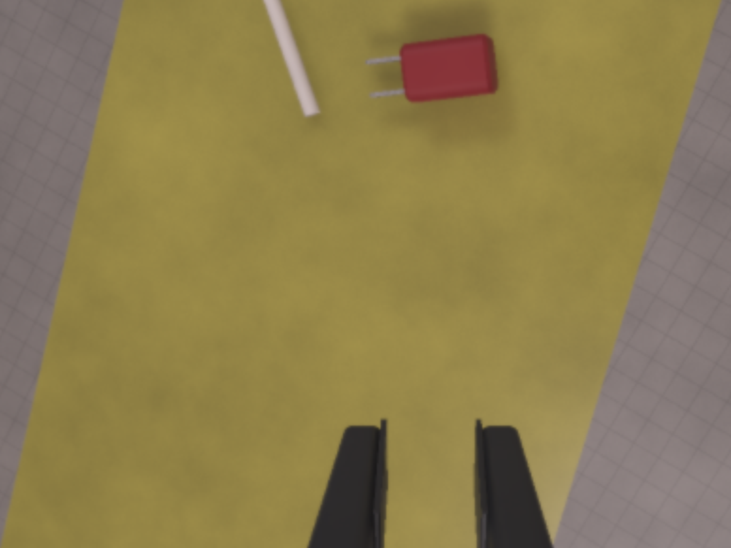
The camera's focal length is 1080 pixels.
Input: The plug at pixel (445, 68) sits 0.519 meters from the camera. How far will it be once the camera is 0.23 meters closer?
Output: 0.289 meters
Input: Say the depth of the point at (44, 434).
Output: about 0.639 meters
